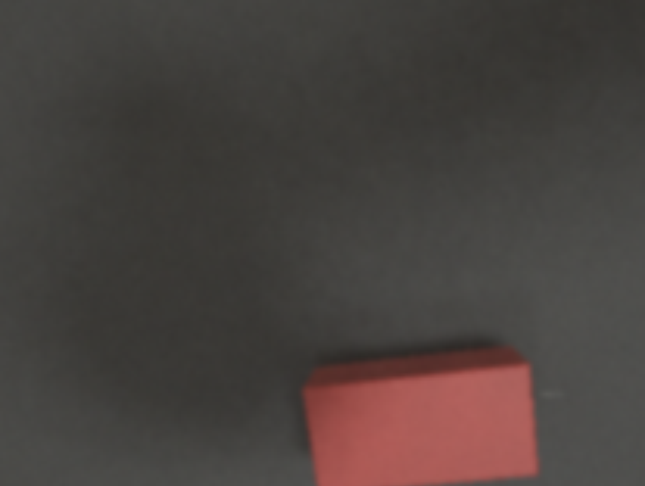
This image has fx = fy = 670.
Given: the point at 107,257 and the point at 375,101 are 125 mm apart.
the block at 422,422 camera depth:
229 mm
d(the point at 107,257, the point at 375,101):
125 mm
